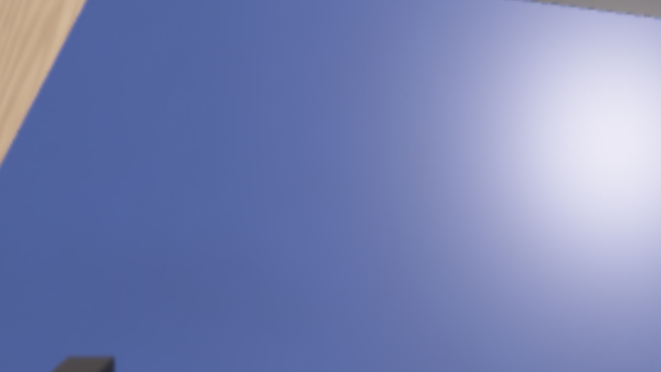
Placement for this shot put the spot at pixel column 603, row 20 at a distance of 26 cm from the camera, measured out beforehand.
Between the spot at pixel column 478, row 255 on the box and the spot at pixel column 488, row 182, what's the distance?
2.1 cm
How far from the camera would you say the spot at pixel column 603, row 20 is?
It's 26 cm.
